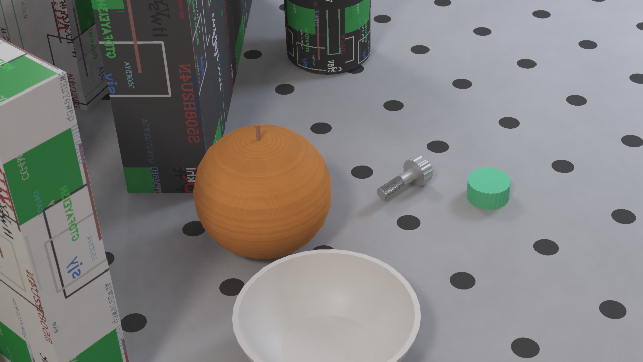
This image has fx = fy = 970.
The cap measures 0.026m across.
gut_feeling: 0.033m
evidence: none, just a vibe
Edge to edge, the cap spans 0.026m.
